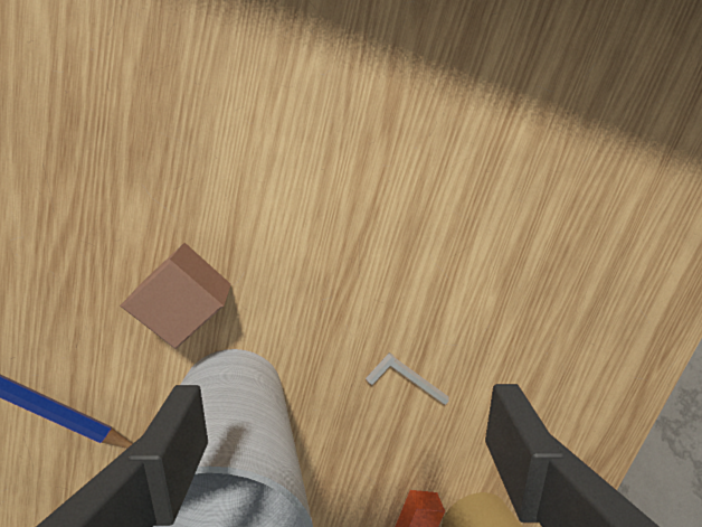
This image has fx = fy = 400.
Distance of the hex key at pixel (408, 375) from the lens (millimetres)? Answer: It's roughly 271 mm from the lens.
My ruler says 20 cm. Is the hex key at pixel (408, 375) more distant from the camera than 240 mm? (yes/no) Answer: No
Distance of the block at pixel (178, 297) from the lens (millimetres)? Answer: It's 147 mm away.
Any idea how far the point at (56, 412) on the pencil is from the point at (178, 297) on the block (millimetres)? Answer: Straight line: 86 mm.
